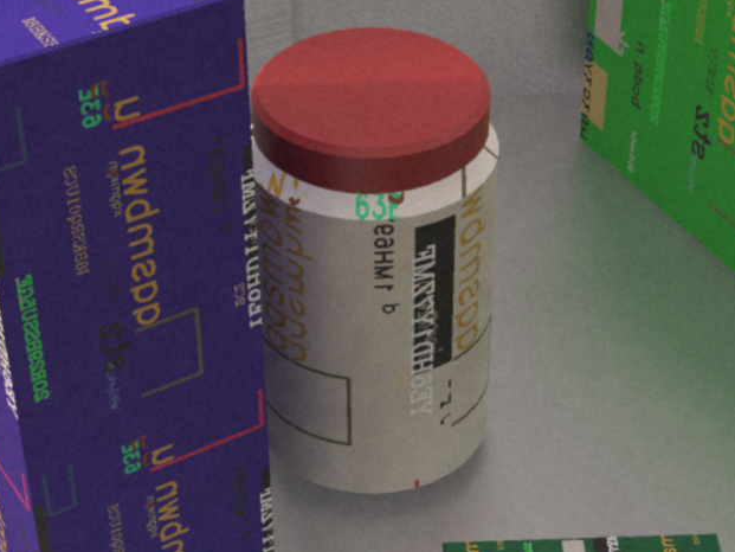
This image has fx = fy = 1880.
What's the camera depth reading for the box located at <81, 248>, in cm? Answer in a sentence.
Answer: The depth is 44.6 centimeters.
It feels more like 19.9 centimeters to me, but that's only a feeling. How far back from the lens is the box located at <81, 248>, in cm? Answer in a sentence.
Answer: The depth is 44.6 centimeters.
